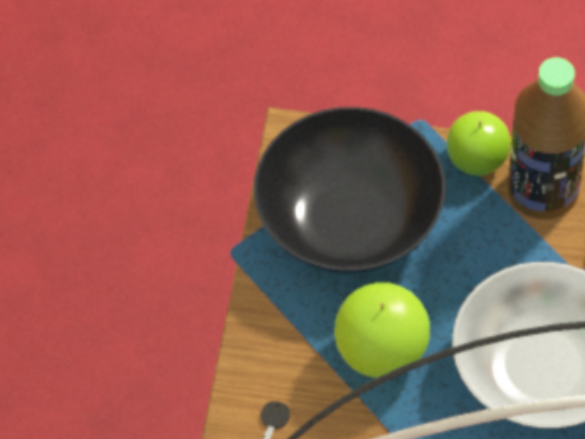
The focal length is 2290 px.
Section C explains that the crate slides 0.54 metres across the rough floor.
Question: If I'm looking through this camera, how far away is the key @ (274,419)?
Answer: Somewhere near 2.01 metres.

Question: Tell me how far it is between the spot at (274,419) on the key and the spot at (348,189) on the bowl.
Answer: Around 0.24 metres, point to point.

